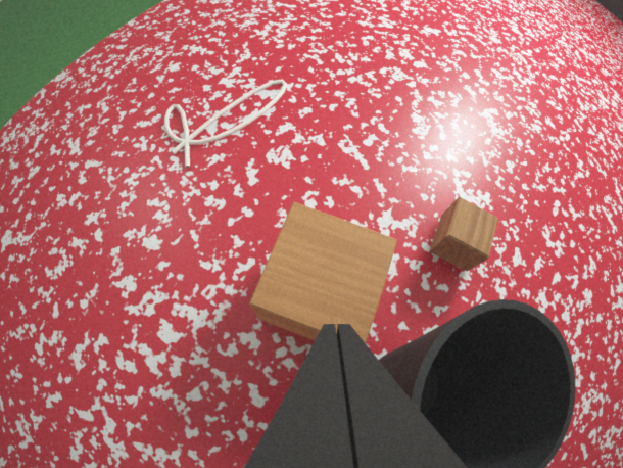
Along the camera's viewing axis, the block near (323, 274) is 14.9 centimetres out.
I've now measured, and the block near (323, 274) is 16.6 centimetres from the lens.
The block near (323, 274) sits 16.6 centimetres from the camera.
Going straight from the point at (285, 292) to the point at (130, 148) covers 20.1 centimetres.
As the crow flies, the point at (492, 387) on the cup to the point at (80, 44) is 258.4 centimetres.
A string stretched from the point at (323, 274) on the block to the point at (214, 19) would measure 34 centimetres.
